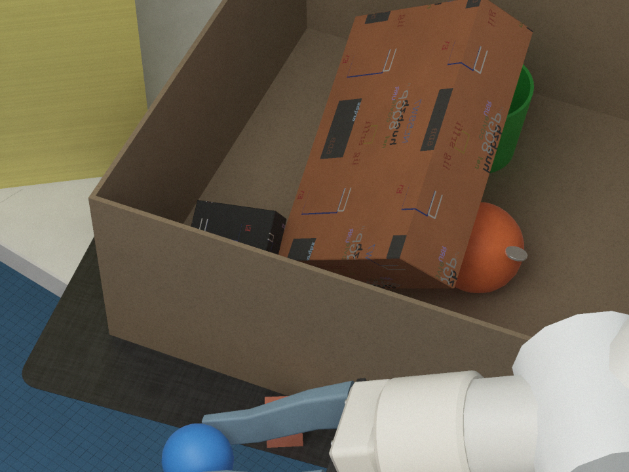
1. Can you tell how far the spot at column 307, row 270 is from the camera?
61.8 in
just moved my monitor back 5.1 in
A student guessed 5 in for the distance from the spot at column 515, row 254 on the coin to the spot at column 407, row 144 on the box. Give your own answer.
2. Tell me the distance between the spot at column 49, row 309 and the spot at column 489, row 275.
50 in
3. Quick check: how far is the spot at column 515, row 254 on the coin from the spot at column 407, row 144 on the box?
5.2 in
